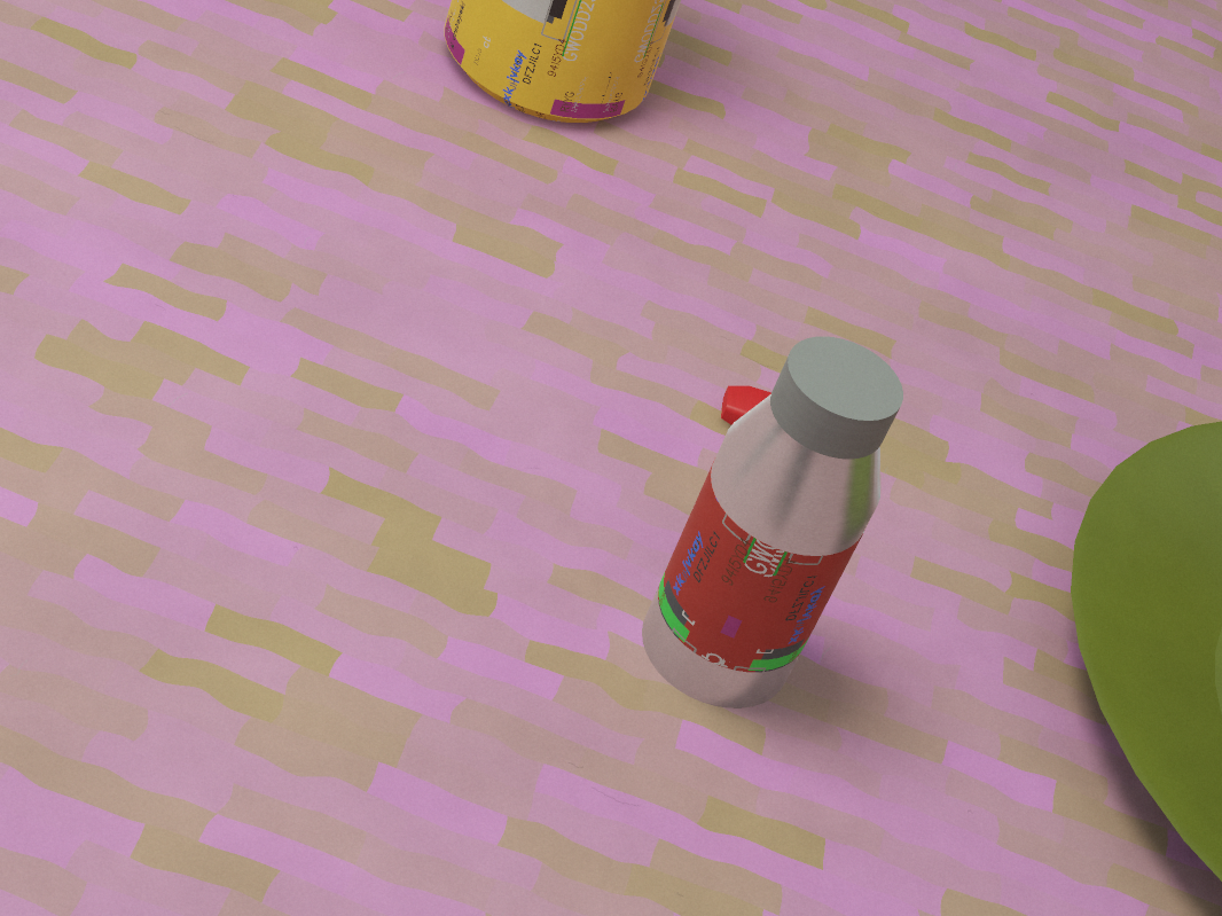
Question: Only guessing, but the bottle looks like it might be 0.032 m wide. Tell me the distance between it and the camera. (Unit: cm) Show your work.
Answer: Actual span ≈ 4.1 cm
Edge pixels: (703, 485), (849, 558)
Apparent span = √((849 − 703)² + (558 − 485)²) = 163 px
Focal length ≈ 2120 px
Depth = focal length × actual span ÷ apparent span = 2120 × 4.1 ÷ 163 = 53.3 cm
